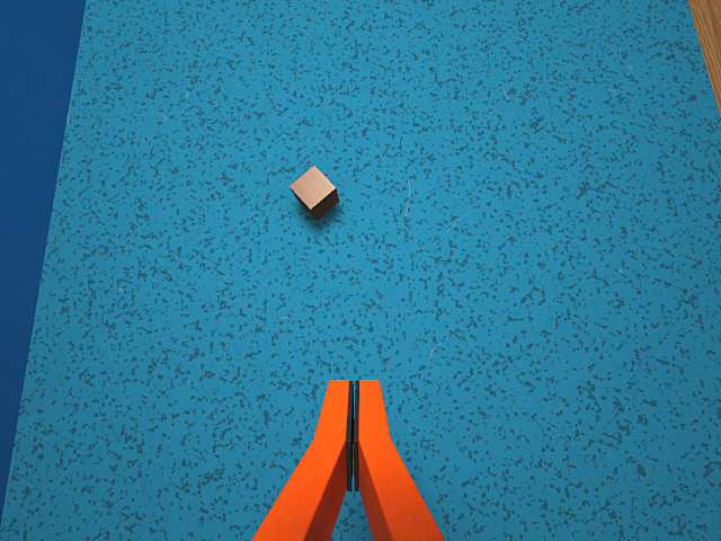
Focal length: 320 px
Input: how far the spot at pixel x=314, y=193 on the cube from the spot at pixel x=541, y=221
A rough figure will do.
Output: ~7 in
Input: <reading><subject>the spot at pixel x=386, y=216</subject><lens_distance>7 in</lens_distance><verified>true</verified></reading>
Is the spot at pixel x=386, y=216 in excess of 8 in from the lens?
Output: No
